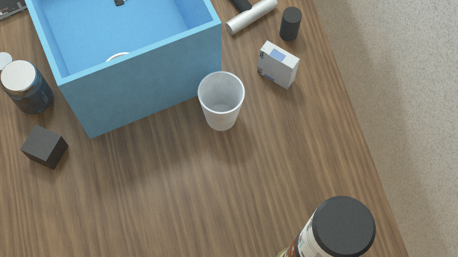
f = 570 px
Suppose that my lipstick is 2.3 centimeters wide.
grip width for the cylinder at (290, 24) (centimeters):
3.5
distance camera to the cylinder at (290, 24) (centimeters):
104.8
